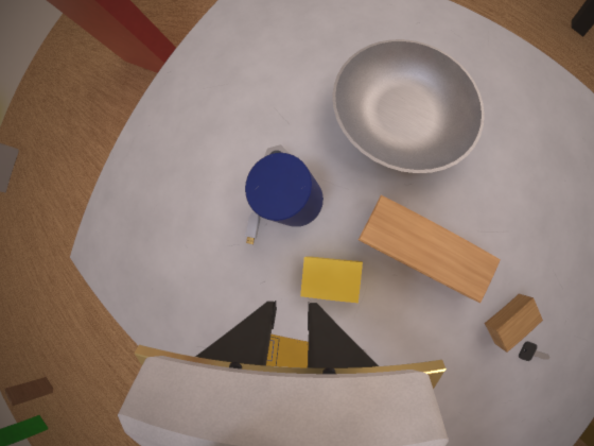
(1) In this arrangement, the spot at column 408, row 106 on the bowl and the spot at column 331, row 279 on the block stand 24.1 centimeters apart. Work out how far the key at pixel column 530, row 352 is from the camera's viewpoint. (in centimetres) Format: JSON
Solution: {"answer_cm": 24.7}
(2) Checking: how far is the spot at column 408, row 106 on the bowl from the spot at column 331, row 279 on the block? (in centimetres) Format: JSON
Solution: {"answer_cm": 24.1}
